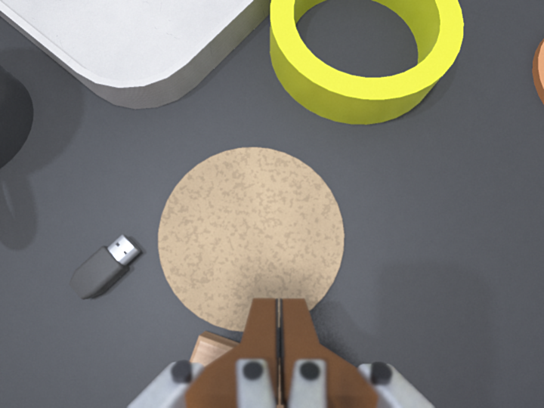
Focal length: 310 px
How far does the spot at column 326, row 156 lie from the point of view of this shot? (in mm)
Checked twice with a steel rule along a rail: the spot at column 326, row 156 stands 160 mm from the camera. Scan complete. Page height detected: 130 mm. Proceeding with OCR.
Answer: 160 mm.
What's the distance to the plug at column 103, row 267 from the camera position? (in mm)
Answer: 135 mm.
